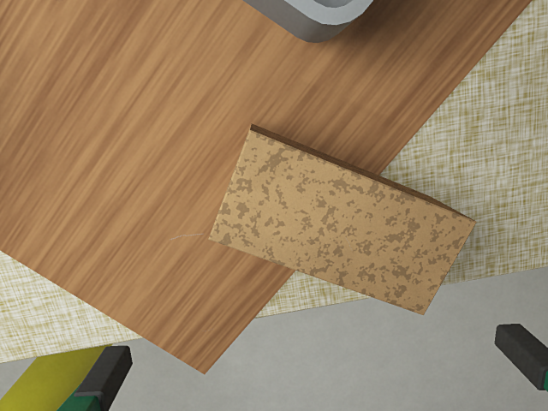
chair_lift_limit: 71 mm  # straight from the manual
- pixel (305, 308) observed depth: 250 mm
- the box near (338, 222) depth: 177 mm
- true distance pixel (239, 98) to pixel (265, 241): 86 mm
